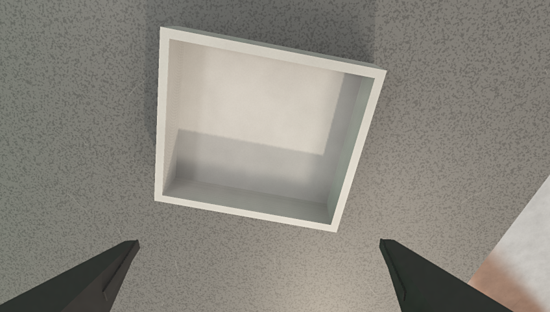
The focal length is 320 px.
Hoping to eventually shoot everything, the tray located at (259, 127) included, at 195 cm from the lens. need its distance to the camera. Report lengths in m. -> around 0.25 metres
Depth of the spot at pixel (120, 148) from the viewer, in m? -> around 0.266 metres
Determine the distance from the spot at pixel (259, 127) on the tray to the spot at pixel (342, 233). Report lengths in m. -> around 0.125 metres
